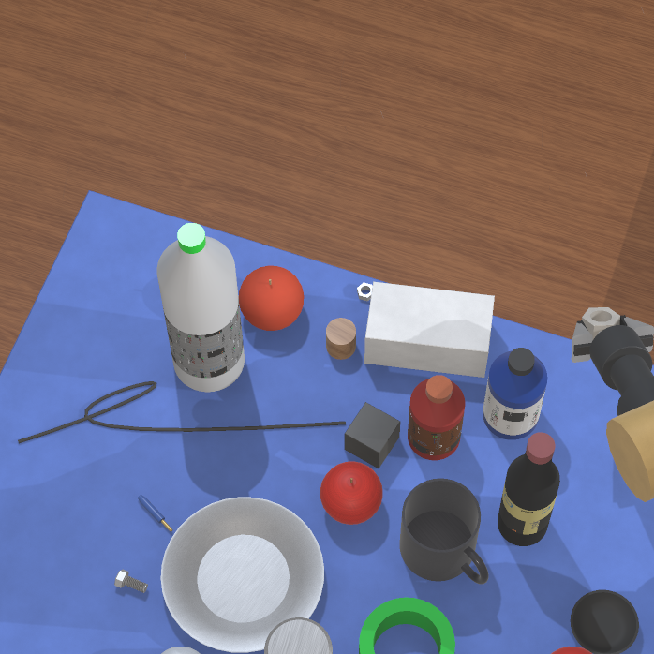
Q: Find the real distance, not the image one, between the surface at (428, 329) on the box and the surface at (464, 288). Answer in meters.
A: 0.93 m
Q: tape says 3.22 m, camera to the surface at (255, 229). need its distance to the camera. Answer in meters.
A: 3.22 m
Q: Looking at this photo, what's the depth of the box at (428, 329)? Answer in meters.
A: 2.25 m
